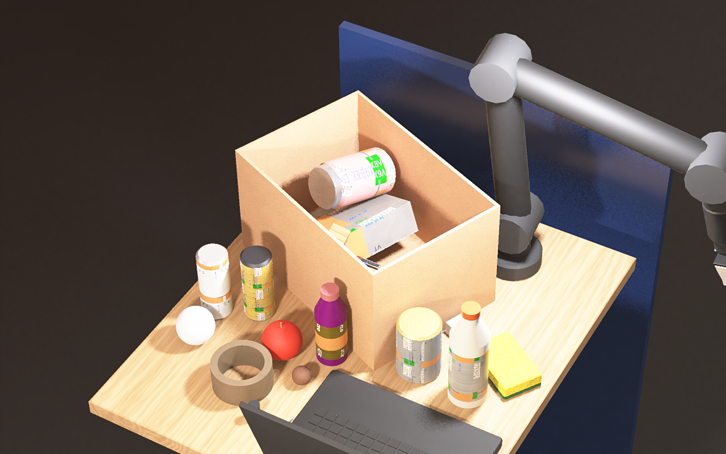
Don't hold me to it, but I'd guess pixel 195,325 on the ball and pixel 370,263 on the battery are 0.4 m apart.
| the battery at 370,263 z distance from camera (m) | 2.9 |
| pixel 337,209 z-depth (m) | 3 |
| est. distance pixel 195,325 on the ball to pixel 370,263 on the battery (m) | 0.3 |
